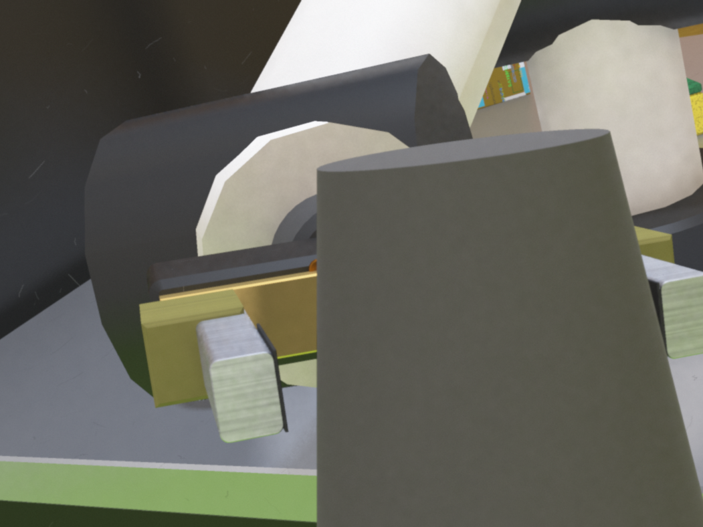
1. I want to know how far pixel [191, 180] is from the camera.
Approximately 408 mm.
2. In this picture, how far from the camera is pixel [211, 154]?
Approximately 410 mm.
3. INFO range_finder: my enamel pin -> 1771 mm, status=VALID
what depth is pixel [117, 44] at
Approximately 1019 mm.
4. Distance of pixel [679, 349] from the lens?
Approximately 238 mm.
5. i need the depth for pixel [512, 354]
Approximately 192 mm.
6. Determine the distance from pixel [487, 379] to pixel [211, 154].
Approximately 235 mm.
